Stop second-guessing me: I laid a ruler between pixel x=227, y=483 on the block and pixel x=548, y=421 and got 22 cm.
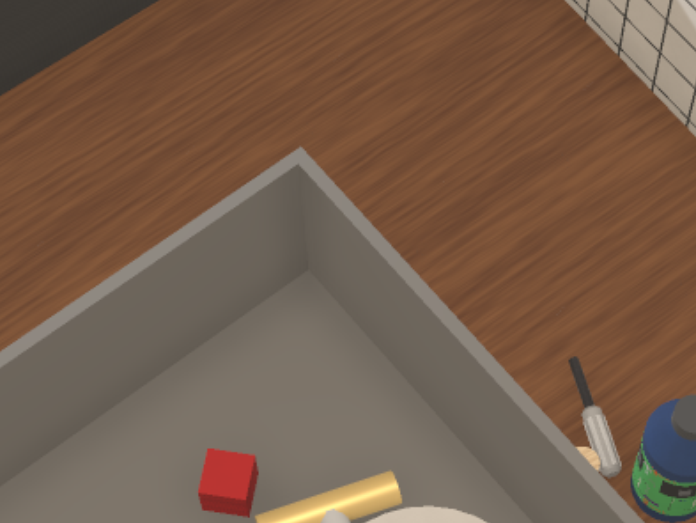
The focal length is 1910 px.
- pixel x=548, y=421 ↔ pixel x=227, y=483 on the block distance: 22 cm
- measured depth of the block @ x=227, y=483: 119 cm
